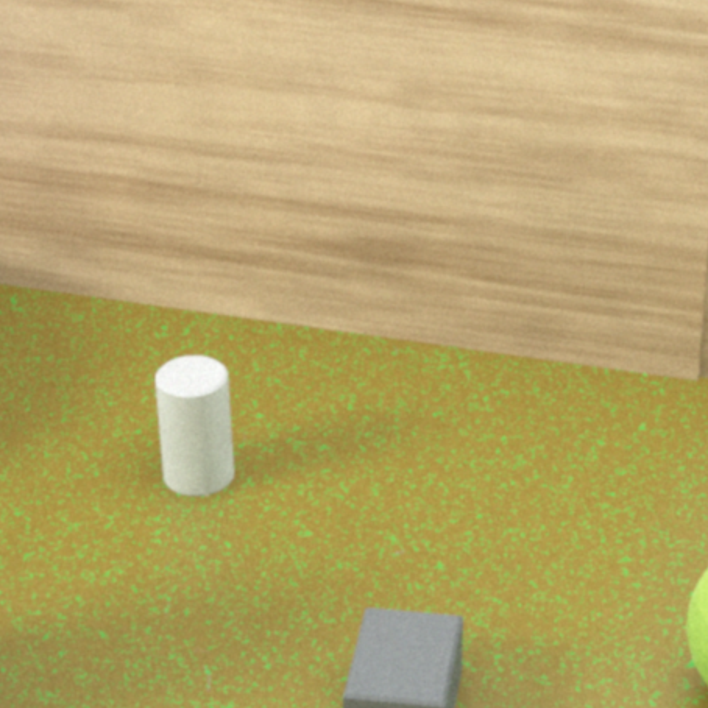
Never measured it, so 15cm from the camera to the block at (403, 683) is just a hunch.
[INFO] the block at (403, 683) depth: 87cm
